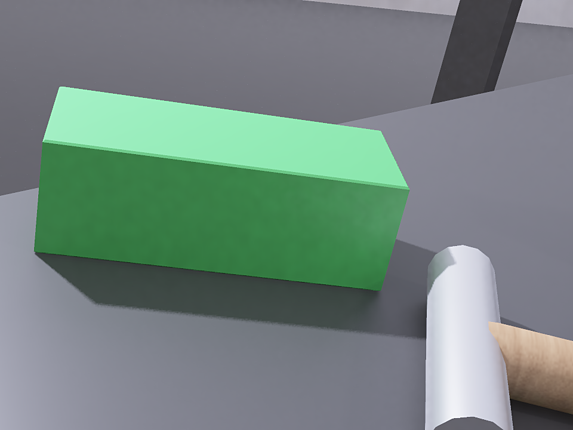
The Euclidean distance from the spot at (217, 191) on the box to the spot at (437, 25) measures 355.2 cm.
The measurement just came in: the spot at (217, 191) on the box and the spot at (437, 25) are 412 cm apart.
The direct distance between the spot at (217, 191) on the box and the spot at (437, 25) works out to 412 cm.
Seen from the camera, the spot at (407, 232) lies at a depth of 50.5 cm.
